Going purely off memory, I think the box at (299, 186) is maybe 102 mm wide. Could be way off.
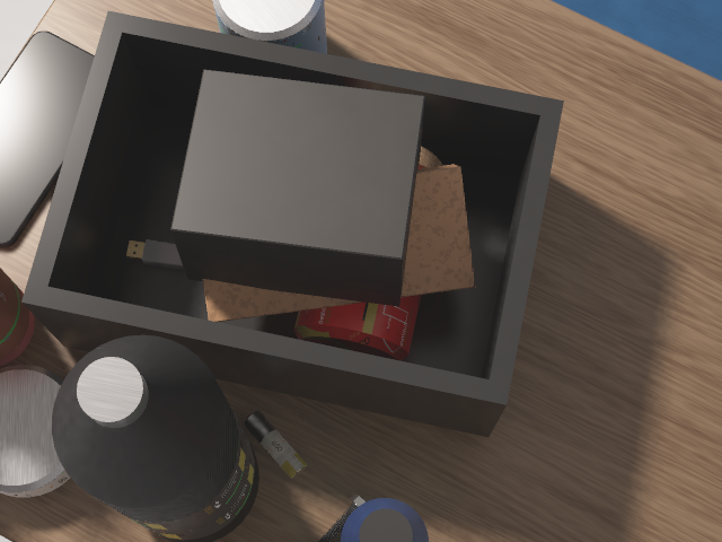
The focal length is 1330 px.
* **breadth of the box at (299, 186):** 136 mm
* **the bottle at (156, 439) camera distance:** 635 mm
